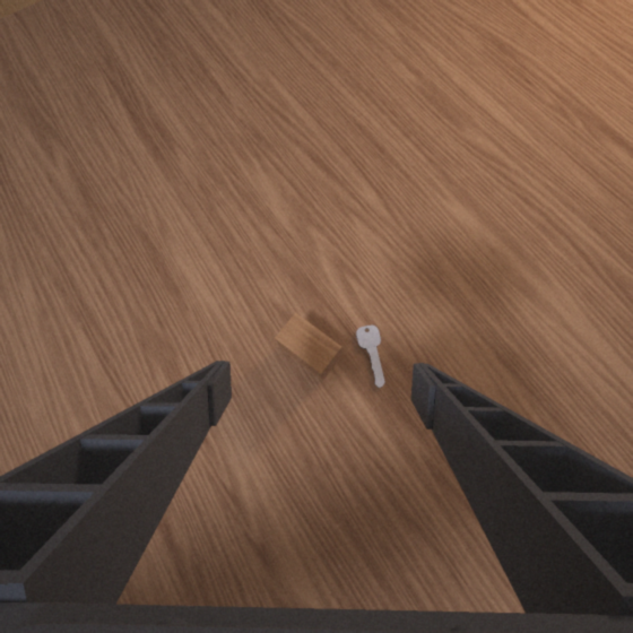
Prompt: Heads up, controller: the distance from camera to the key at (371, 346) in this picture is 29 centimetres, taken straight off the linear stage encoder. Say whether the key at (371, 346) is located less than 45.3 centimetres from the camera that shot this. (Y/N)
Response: Y

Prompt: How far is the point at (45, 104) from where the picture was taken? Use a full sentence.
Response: The point at (45, 104) has a depth from the camera of 39.6 centimetres.

